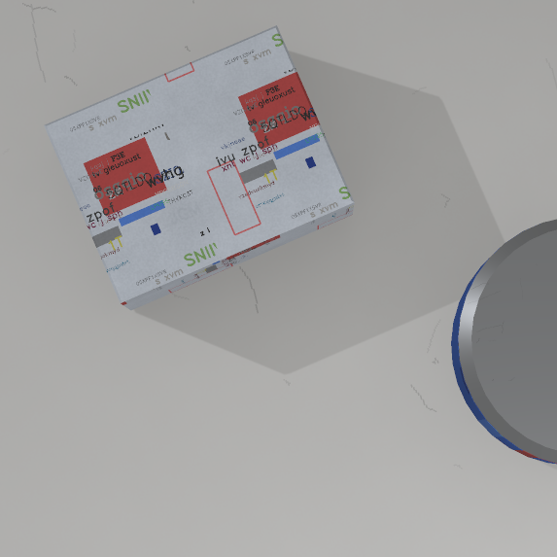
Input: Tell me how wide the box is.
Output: roughly 8.6 centimeters
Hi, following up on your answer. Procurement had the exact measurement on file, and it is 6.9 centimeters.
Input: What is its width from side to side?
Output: 6.9 centimeters
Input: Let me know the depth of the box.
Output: roughly 39.4 centimeters
